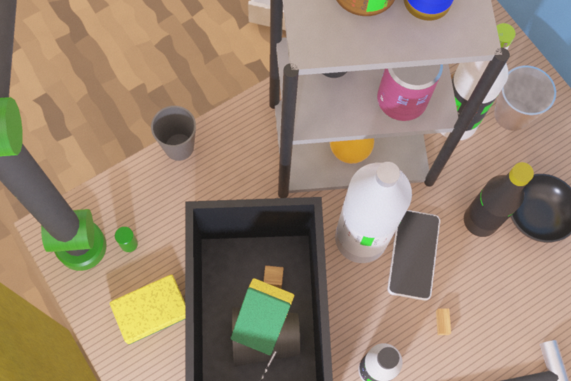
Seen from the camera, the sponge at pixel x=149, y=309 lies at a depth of 1254 millimeters.
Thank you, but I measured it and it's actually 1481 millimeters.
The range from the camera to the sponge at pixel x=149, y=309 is 1481 millimeters.
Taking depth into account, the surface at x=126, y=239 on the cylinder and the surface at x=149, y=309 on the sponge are 137 millimeters apart.
